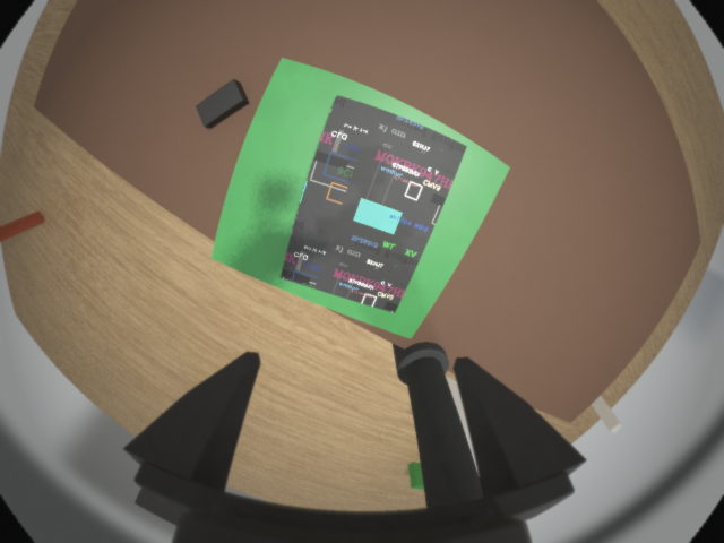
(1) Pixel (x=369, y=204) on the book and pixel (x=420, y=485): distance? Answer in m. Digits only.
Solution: 2.743
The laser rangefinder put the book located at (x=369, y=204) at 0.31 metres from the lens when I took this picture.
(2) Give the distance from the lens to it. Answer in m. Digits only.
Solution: 0.31
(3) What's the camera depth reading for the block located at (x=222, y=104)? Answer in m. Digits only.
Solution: 0.248
